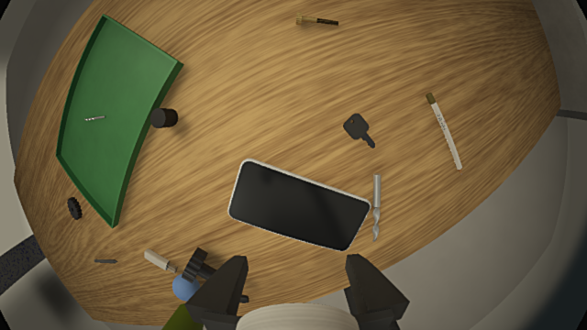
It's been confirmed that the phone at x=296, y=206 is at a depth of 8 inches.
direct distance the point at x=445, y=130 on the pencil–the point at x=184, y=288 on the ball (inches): 15
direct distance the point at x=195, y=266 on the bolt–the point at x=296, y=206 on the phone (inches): 5
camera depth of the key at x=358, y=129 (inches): 8
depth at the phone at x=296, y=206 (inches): 8
